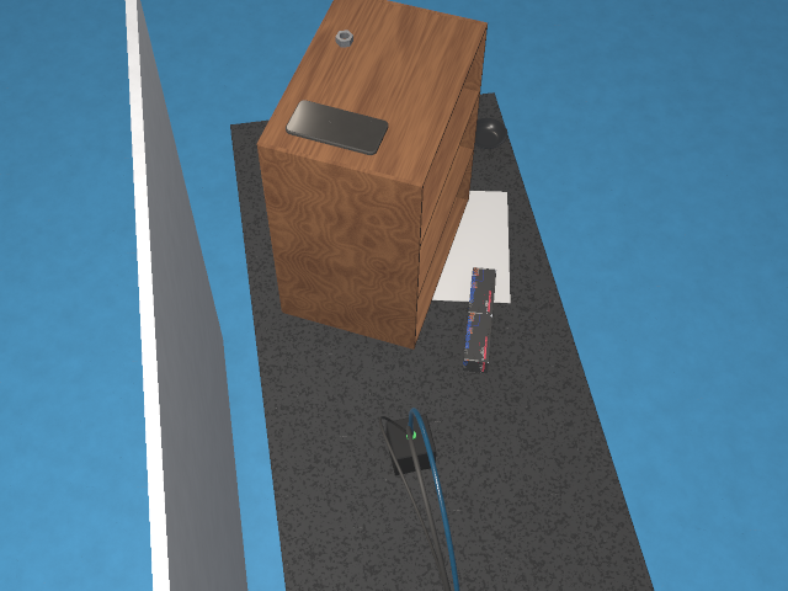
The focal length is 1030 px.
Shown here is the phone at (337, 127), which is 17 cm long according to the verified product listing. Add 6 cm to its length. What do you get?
23 cm
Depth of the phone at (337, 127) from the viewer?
185 cm
